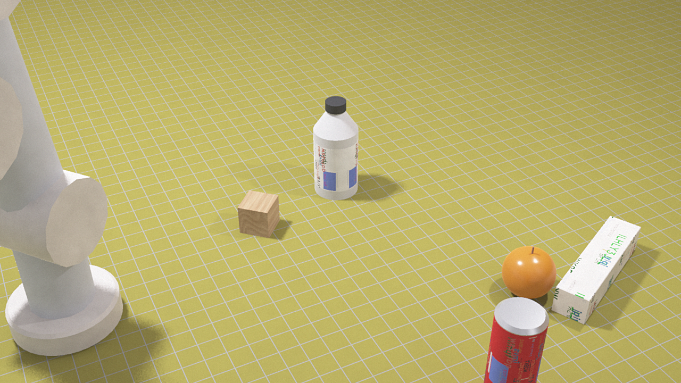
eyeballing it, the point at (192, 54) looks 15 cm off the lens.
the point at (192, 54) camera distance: 156.6 cm
